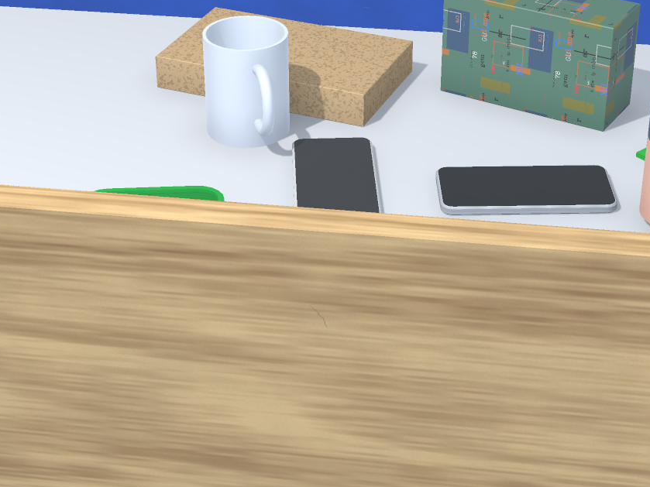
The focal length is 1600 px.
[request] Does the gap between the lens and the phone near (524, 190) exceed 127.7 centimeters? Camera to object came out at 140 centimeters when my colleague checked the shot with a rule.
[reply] Yes
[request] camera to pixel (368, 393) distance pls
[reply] 78.5 centimeters
